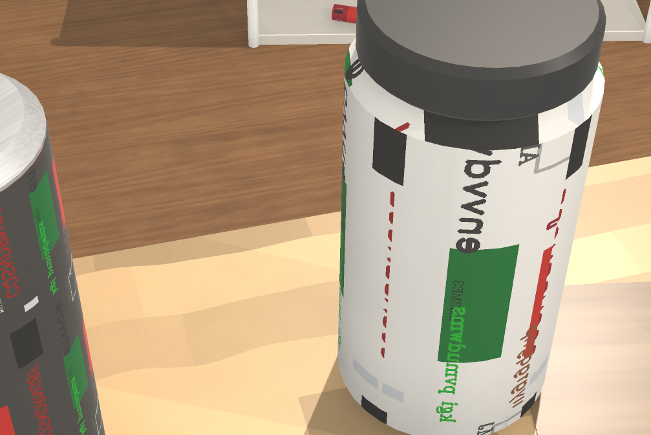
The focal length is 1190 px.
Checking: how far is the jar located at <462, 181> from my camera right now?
about 28.3 cm

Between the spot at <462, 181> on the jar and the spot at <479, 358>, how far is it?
about 6.5 cm

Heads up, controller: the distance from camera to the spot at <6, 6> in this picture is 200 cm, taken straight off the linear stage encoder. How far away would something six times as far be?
1200 cm

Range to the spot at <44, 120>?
about 26.6 cm

